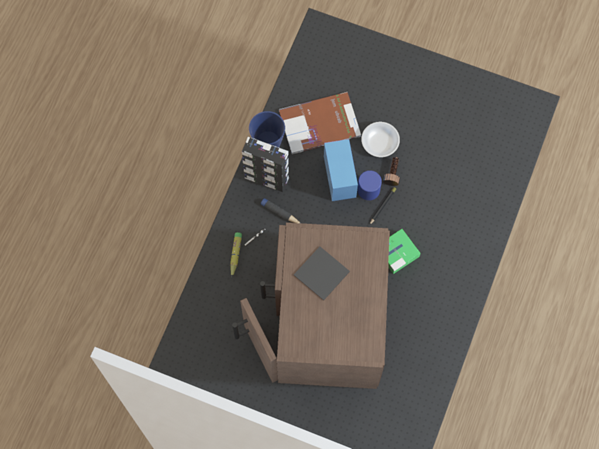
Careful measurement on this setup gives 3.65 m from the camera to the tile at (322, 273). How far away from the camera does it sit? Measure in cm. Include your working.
Distance ≈ 365.0 cm (given)
So the depth is 365.0 cm.
